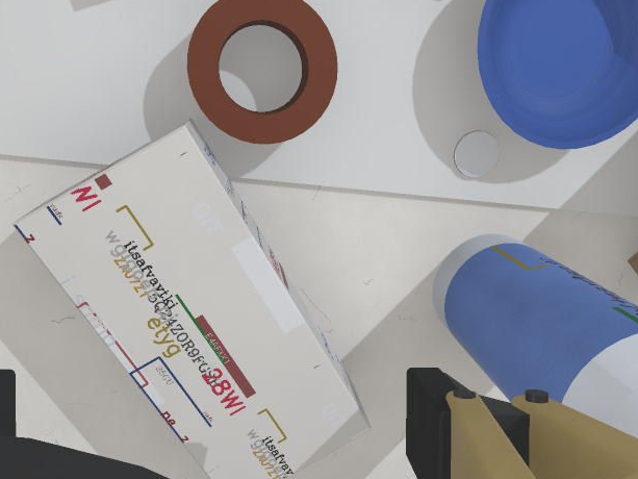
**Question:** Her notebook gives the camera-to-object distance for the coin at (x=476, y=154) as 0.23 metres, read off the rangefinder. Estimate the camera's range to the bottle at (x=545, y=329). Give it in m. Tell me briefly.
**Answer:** 0.172 metres from the camera.

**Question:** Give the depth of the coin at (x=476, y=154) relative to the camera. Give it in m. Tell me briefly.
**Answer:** From what you told me, 0.23 metres.

